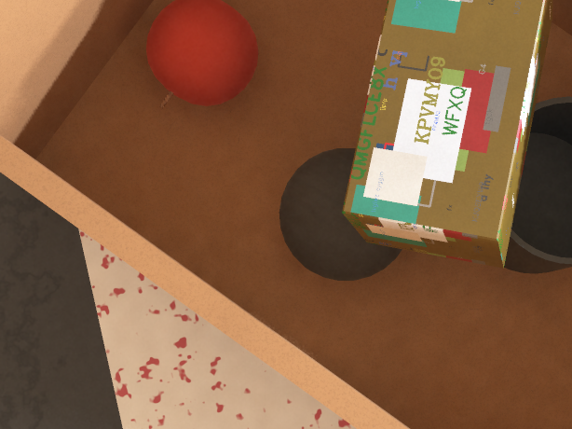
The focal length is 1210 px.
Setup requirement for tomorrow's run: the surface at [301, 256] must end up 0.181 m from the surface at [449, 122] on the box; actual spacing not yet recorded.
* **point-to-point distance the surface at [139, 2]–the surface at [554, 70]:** 0.24 m
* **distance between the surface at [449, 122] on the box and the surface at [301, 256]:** 0.145 m
